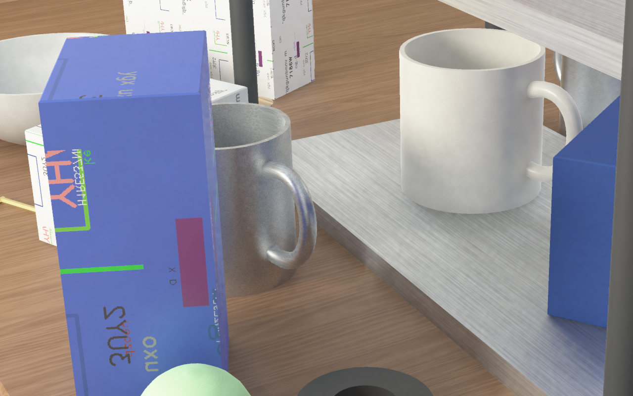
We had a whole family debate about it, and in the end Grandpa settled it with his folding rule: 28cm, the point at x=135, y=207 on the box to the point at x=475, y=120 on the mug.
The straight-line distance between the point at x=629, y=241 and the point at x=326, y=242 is 31.4cm.
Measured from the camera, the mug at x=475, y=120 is 78.1cm away.
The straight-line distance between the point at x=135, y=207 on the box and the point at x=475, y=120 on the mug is 28cm.
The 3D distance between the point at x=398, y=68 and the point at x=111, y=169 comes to 59.6cm.
